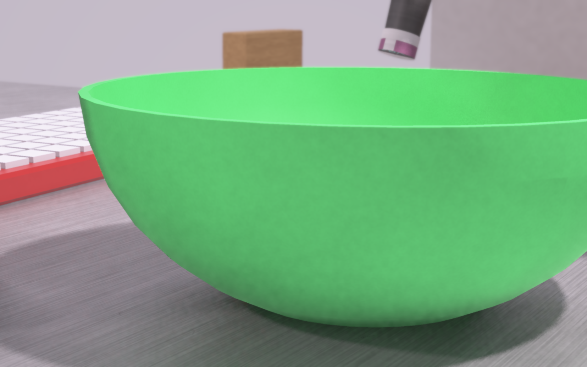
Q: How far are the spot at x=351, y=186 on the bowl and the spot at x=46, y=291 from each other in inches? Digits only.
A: 5.3
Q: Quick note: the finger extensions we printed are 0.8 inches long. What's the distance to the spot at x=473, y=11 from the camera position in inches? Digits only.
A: 197.2
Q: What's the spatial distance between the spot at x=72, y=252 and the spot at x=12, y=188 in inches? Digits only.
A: 3.8
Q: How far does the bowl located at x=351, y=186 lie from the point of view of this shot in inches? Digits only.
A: 9.5
